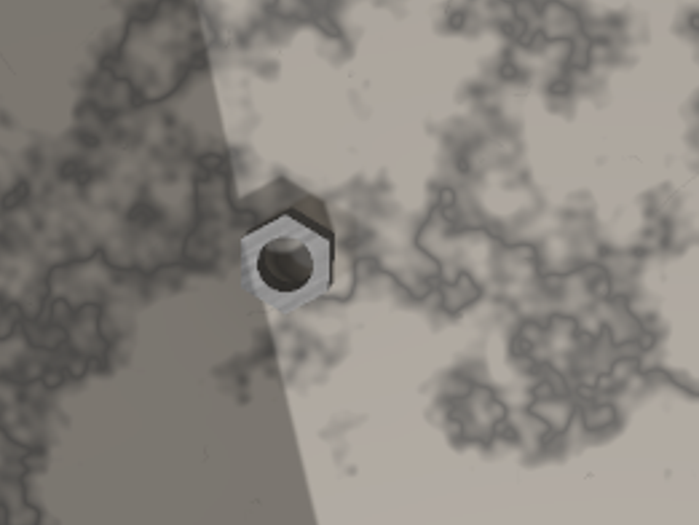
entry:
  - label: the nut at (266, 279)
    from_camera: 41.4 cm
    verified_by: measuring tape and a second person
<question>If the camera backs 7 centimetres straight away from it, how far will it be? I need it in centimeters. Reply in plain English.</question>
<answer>That comes to 48.4 centimetres.</answer>
